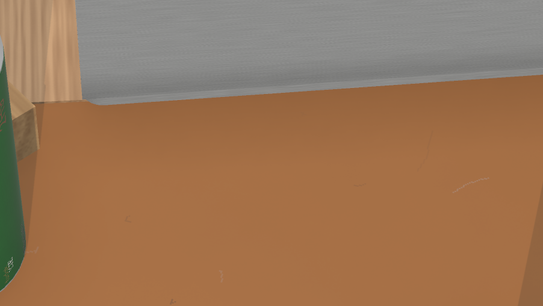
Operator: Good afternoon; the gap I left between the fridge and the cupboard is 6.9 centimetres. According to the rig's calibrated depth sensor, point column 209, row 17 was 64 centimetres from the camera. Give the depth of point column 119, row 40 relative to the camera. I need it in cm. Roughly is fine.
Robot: 65 centimetres
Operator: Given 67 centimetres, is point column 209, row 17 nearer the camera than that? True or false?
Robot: true
